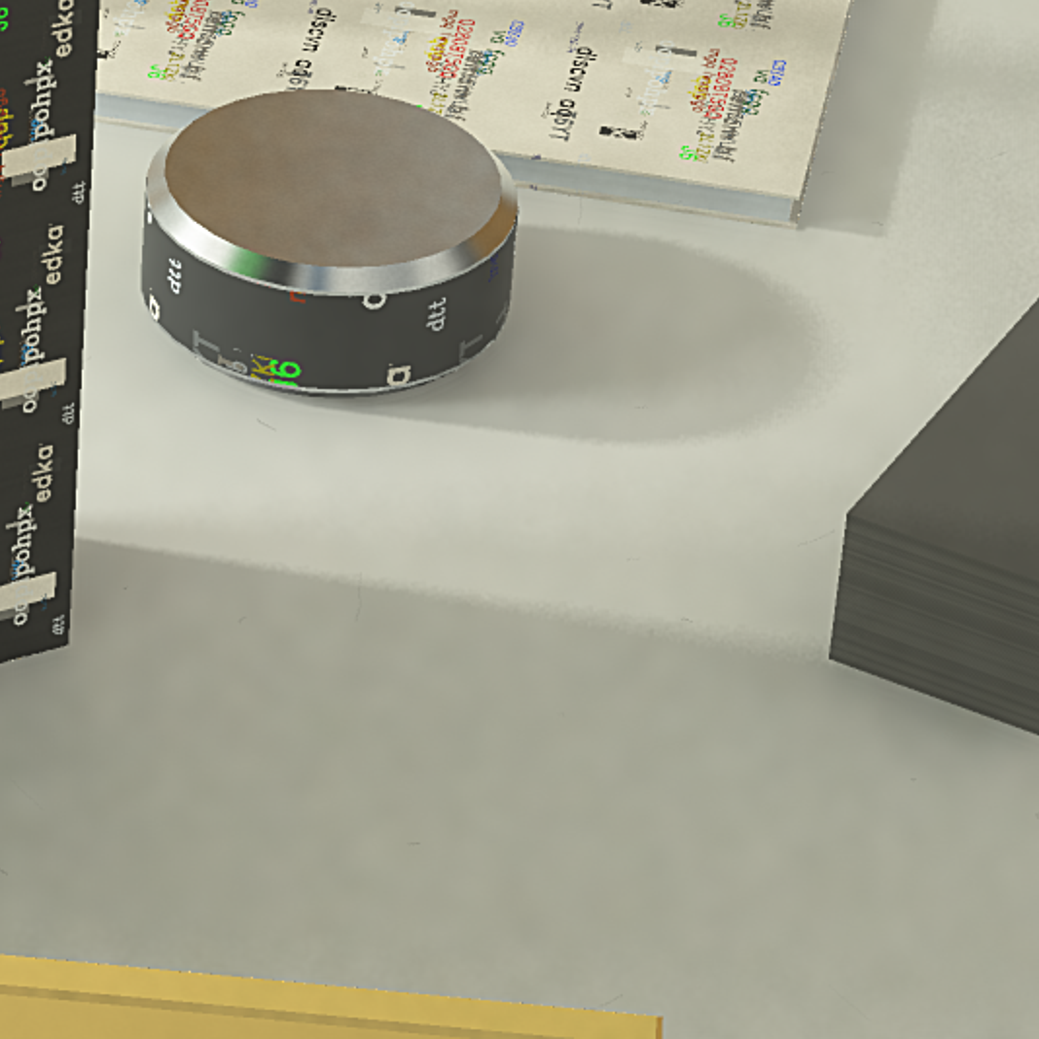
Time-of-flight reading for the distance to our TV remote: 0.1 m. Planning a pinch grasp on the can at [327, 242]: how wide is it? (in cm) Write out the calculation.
Distance ≈ 143.4 cm
Edges: (144, 231), (511, 255)
Apparent size = √((511 - 144)² + (255 - 231)²) = 368 px
Focal length ≈ 6350 px
Physical size = distance · apparent size / focal length = 143.4 · 368 / 6350 = 8.3 cm
